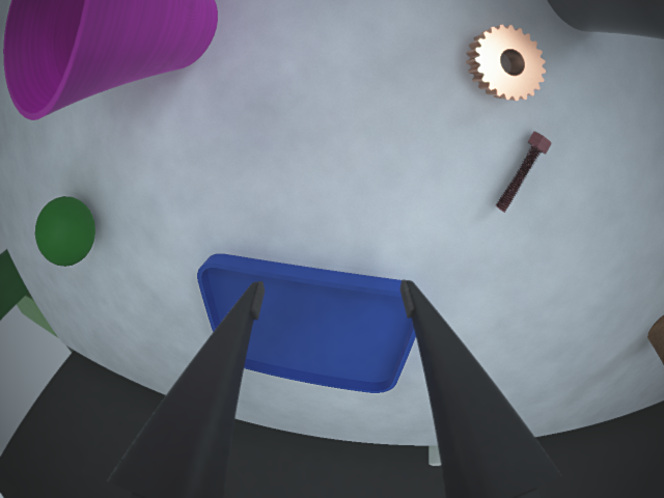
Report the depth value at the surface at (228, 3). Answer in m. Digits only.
0.116

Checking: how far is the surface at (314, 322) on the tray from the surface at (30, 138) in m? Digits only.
0.382

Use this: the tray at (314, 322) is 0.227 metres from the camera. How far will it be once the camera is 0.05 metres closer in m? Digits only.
0.177

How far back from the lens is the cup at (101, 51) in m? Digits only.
0.059

